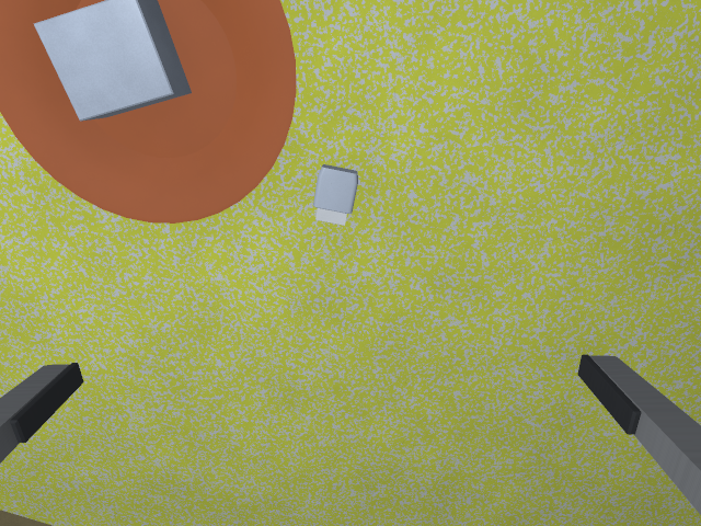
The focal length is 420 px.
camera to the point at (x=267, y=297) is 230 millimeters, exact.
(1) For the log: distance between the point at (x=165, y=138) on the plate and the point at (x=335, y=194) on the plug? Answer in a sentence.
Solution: In the real scene, the point at (x=165, y=138) on the plate and the point at (x=335, y=194) on the plug are separated by 83 millimeters, point to point.
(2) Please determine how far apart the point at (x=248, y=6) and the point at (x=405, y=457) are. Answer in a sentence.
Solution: As the crow flies, the point at (x=248, y=6) to the point at (x=405, y=457) is 265 millimeters.
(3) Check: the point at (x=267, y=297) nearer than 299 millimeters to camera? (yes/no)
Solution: yes
